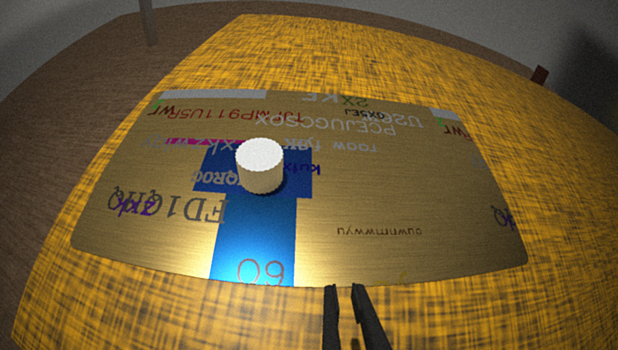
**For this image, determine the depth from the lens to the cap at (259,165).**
7.3 inches

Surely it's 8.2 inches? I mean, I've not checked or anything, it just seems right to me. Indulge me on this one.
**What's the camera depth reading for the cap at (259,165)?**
7.3 inches

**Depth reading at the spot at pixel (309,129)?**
10.3 inches

